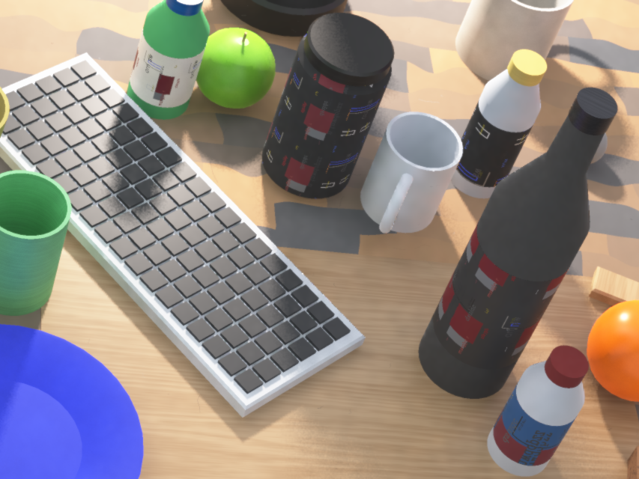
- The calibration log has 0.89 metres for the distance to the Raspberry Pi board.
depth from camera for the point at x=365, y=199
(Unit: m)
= 1.62
